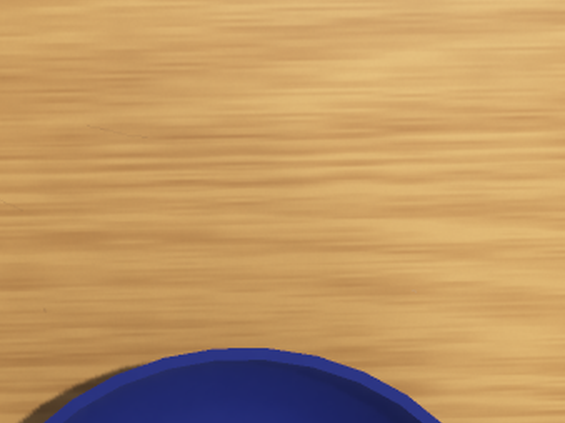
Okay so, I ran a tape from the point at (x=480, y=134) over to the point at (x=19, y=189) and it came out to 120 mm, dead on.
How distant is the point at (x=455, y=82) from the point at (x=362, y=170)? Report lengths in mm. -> approx. 33 mm
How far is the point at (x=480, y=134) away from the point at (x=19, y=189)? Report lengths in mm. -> 120 mm
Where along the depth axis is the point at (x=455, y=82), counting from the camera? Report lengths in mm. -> approx. 270 mm
